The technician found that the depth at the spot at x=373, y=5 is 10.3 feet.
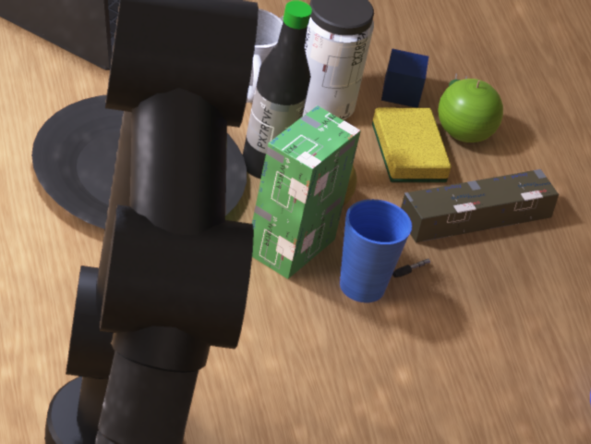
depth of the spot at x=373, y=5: 10.3 feet.
